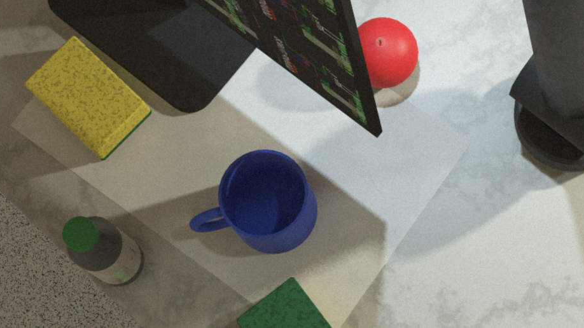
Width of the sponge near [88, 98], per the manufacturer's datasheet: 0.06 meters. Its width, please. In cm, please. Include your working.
True size = 6.0 cm (from the question)
Answer: 6.0 cm
